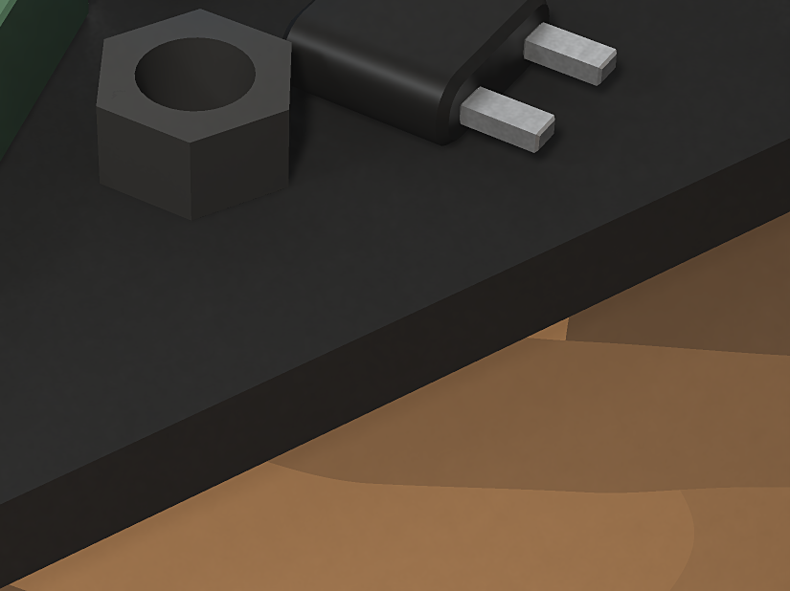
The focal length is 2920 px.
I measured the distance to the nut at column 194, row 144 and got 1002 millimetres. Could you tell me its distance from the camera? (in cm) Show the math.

Distance ≈ 100.2 cm (given)
There's nothing to calculate: the depth is 100.2 cm.
